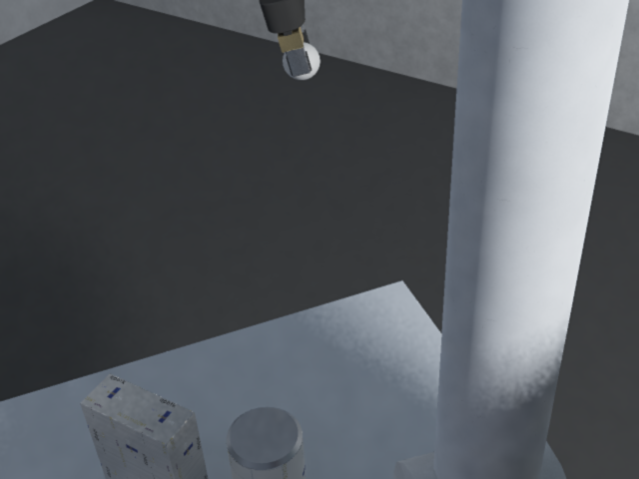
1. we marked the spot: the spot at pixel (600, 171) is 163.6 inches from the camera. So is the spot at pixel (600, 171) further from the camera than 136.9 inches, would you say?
Yep
